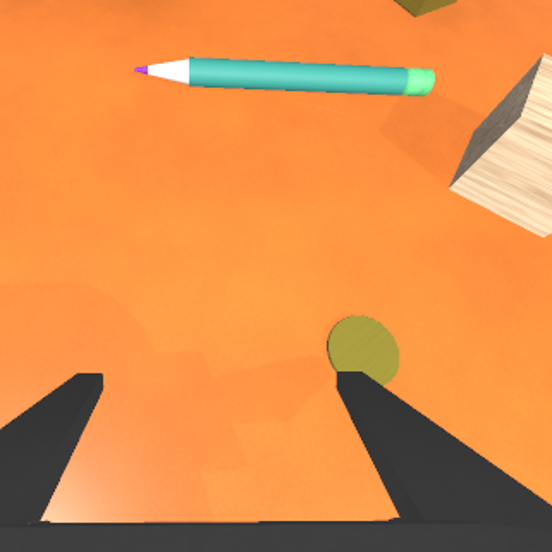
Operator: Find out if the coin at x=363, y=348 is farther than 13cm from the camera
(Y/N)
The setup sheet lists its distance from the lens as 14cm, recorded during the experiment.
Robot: Y
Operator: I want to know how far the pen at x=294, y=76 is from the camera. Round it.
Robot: ~18cm
